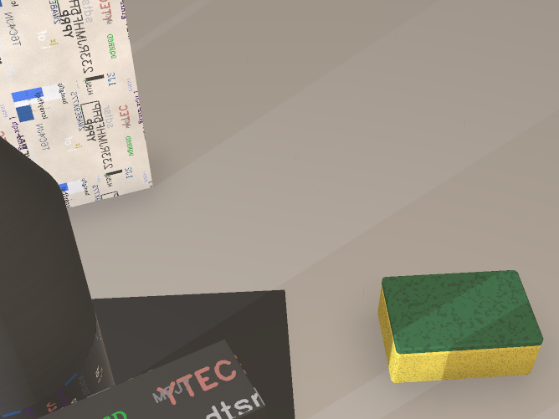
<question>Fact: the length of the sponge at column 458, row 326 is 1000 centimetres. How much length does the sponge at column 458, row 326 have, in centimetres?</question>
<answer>About 10.6 centimetres, going by the photo. Is 1000 centimetres a typo?</answer>
